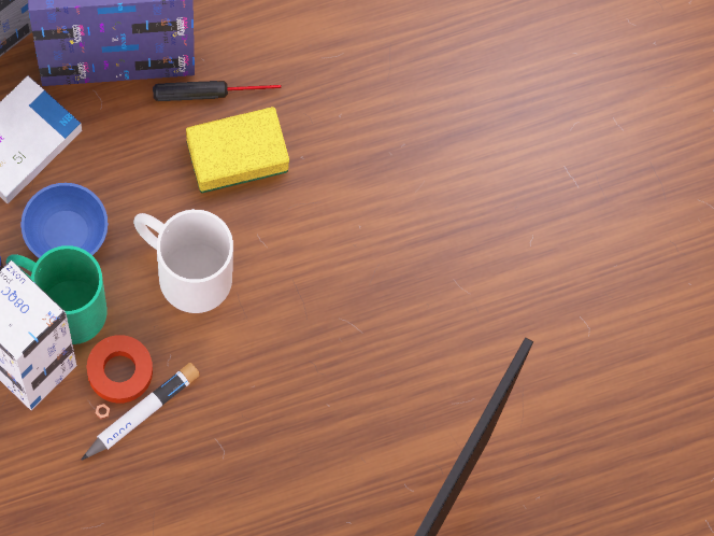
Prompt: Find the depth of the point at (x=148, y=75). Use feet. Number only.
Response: 8.8

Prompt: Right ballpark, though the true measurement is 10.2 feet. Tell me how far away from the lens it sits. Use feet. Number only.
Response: 10.2

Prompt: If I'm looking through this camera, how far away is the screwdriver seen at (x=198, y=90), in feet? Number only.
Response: 10.2

